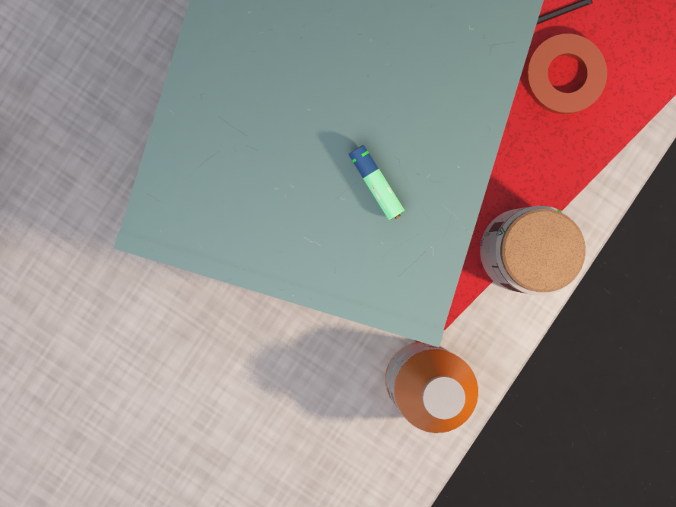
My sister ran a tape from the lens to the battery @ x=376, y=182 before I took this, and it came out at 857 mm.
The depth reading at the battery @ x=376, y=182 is 857 mm.
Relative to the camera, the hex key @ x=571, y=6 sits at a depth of 1242 mm.
